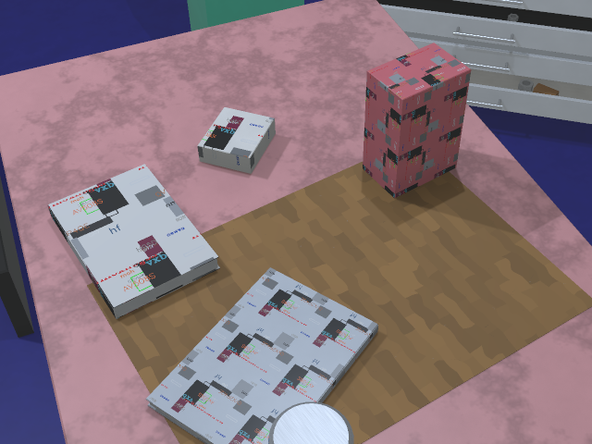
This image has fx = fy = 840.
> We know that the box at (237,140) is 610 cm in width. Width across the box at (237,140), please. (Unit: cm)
About 7.7 cm, going by the photo. Is 610 cm a typo?
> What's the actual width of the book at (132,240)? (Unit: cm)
~12.8 cm
